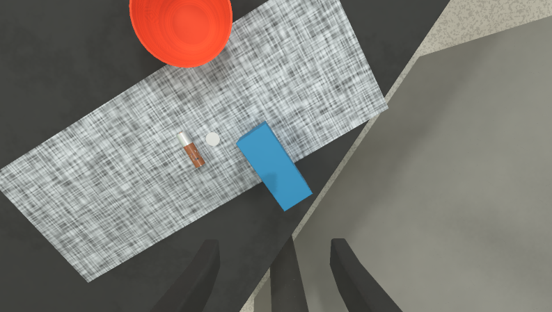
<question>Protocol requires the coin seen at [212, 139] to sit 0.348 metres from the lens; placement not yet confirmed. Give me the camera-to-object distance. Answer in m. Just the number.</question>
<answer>0.409</answer>
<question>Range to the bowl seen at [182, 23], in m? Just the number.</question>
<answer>0.365</answer>
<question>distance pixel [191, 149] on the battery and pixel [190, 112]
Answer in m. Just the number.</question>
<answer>0.063</answer>
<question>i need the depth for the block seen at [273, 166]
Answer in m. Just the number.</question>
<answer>0.354</answer>
